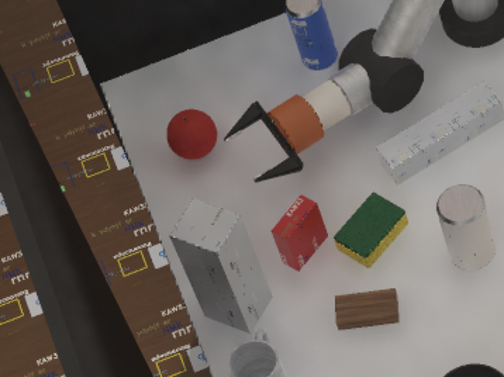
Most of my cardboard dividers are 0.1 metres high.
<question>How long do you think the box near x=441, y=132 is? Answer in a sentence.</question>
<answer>I'd put the box near x=441, y=132 at 0.19 metres.</answer>
